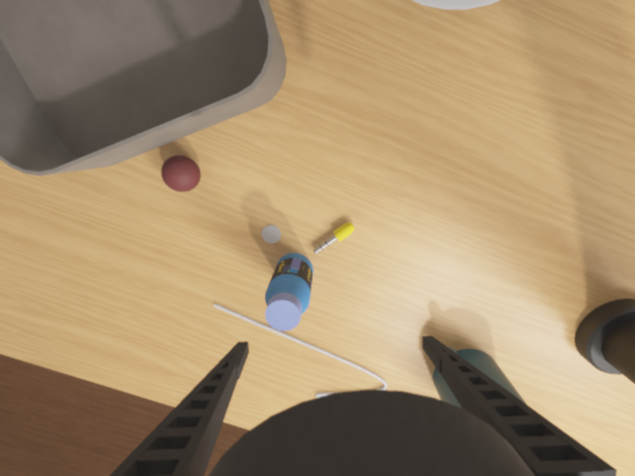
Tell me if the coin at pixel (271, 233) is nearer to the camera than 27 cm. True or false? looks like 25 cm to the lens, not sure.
False
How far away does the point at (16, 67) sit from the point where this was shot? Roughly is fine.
28 cm
